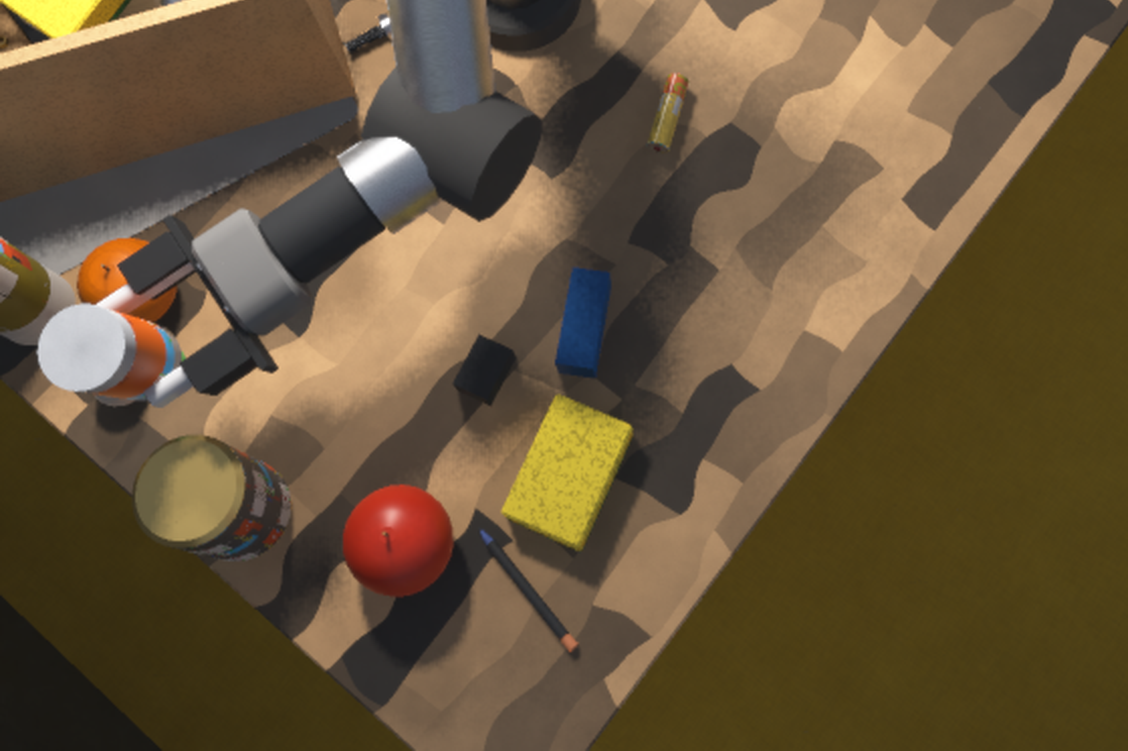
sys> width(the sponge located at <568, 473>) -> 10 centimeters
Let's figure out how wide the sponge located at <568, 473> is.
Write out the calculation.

Real size = 10.0 cm, as given
There's nothing to calculate: the width is 10.0 cm.
